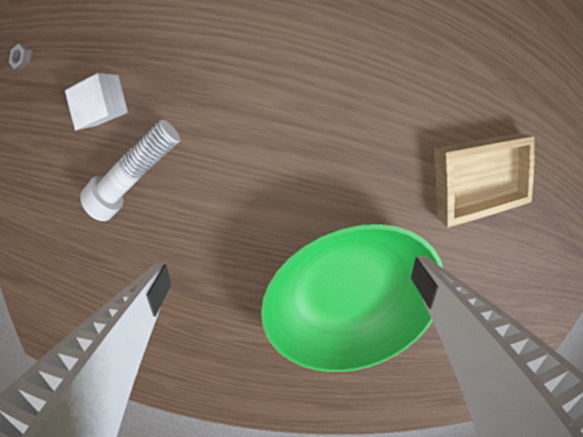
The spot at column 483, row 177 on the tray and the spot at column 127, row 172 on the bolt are 27 centimeters apart.
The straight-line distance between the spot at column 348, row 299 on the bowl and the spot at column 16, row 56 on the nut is 36 centimeters.
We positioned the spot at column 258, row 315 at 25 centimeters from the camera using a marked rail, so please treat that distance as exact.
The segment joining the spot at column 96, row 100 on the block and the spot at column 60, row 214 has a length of 12.3 centimeters.
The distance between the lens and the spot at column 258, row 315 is 25 centimeters.
